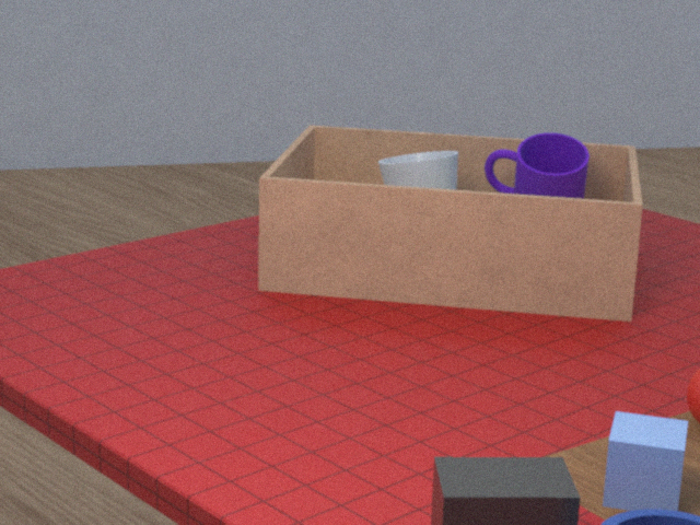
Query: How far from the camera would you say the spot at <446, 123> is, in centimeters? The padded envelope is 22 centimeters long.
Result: The depth is 462.1cm.
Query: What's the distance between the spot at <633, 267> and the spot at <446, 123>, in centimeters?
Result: The distance is about 331.3cm.
